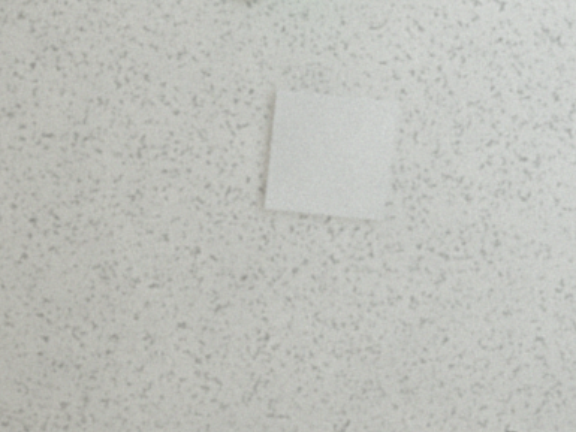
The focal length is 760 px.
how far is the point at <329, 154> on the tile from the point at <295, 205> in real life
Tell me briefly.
Just about 3.5 cm.
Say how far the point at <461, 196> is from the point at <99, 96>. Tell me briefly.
approx 21.5 cm
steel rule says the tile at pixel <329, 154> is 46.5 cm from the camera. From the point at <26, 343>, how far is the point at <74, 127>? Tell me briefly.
14.1 cm
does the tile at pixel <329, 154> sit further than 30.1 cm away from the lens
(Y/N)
Y
